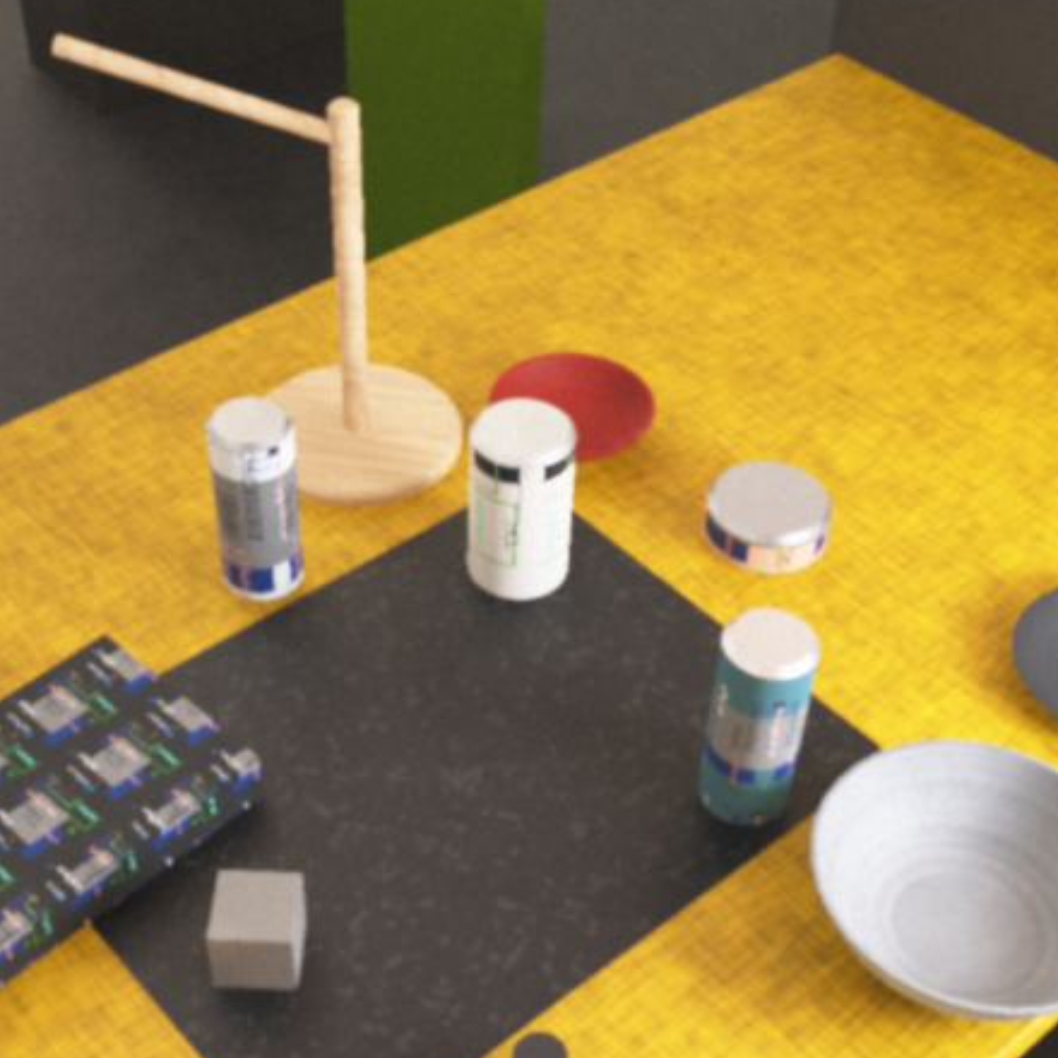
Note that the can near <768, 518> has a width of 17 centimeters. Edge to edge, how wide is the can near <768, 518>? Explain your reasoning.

Real span = 17.0 cm (your figure)
So the width is 17.0 cm.
